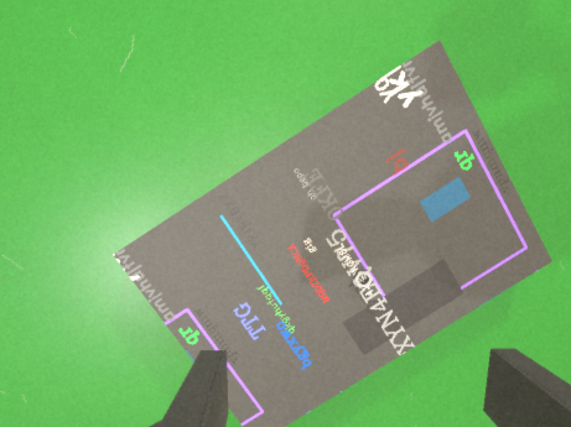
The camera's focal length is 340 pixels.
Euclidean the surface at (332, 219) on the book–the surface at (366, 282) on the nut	1.7 inches
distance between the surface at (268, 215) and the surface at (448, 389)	7.4 inches
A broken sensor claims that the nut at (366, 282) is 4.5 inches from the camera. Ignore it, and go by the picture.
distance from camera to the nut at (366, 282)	8 inches
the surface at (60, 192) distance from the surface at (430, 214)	9 inches
